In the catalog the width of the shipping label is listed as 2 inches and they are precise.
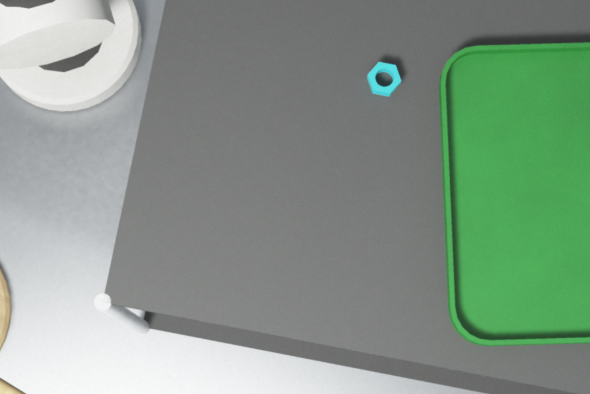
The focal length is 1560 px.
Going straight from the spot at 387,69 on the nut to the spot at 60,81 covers 14.2 inches.
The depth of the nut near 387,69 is 40.4 inches.
